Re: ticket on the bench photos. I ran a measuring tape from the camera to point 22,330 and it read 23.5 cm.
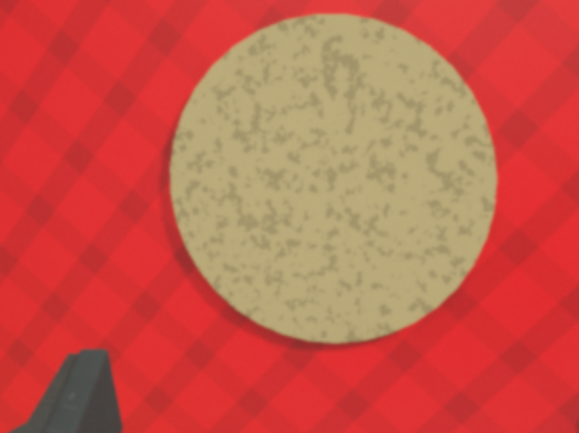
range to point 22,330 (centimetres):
23.5
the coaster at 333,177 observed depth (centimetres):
19.9
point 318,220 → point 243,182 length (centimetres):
2.4
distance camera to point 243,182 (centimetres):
20.5
